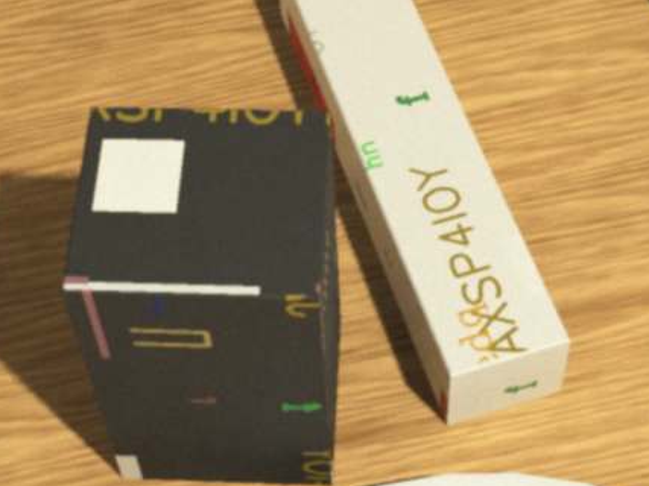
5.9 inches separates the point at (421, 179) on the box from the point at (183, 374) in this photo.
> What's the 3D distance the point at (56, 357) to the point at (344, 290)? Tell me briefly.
Straight line: 4.8 inches.
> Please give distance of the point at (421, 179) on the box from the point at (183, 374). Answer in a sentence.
No need to estimate: it's 5.9 inches.
